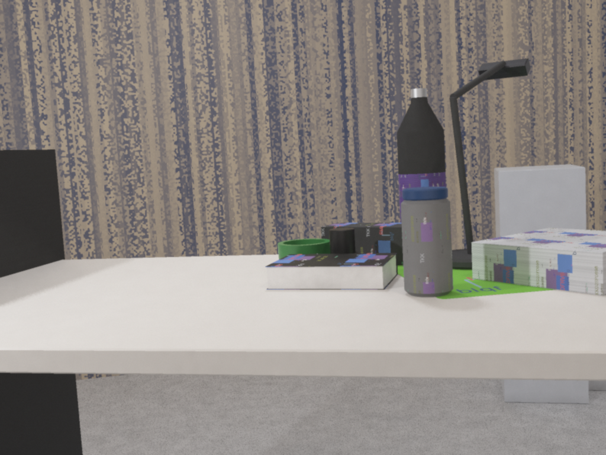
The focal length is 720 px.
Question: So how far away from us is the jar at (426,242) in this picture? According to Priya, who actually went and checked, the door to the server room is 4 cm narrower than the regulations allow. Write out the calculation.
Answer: Real size ≈ 6.6 cm
Edge pixels: (402, 243), (451, 241)
Apparent size = √((451 - 402)² + (243 - 241)²) = 49 px
Distance from the camera = focal length · real size / apparent size = 720 · 6.6 / 49 = 97.0 cm
